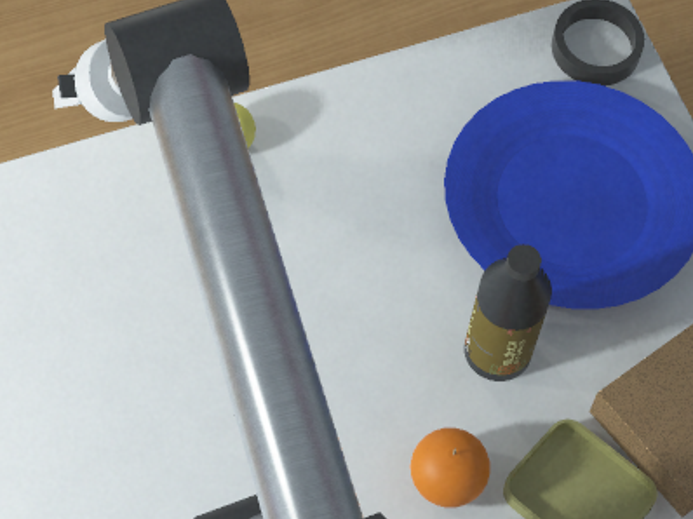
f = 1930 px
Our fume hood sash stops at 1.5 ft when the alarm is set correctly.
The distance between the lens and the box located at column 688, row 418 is 5.9 ft.
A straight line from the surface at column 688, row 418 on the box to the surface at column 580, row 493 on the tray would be 0.4 ft long.
